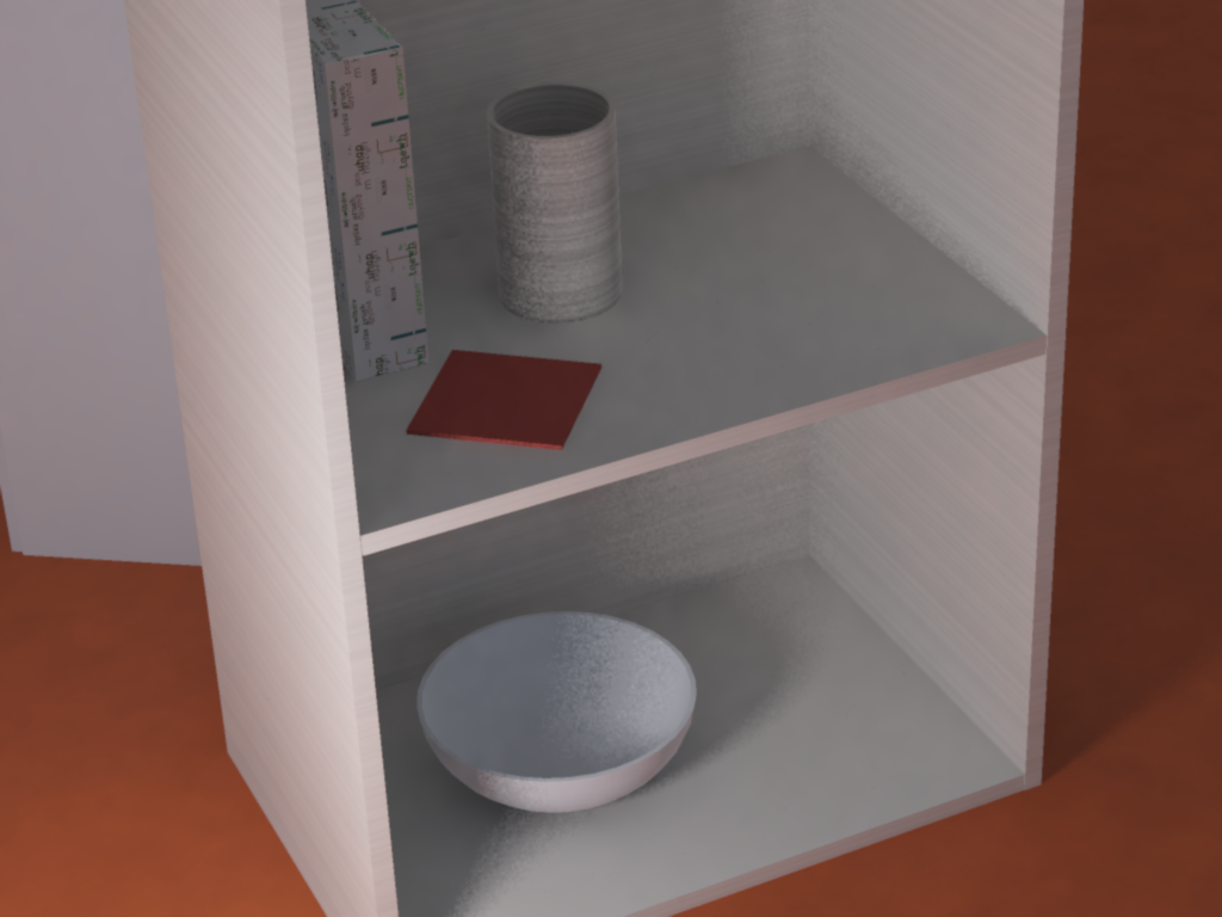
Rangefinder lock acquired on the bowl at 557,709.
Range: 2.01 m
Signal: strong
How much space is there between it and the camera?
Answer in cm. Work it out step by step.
Distance from the camera = 201.0 cm, as given
No estimate is needed, so the answer is 201.0 cm.
